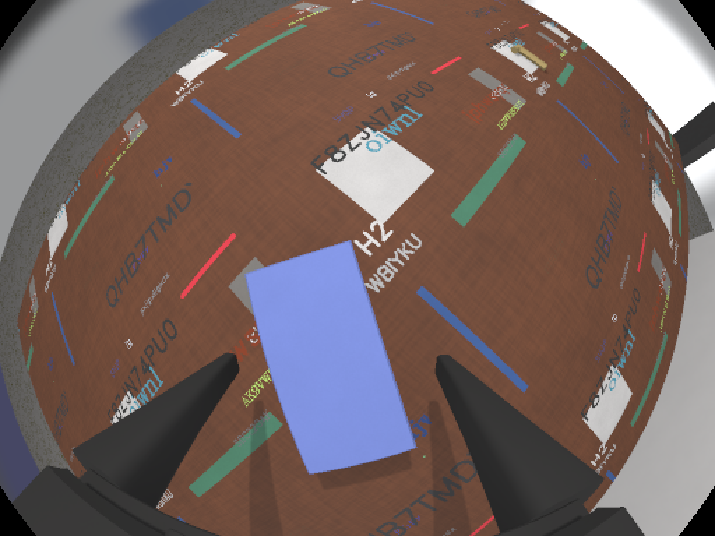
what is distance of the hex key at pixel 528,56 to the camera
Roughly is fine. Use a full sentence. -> The hex key at pixel 528,56 sits 7 inches from the camera.
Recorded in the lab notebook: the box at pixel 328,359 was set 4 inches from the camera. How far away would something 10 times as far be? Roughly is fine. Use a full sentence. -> That would be 40 inches.
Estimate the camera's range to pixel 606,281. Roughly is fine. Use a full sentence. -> The camera is separated from pixel 606,281 by 5 inches.
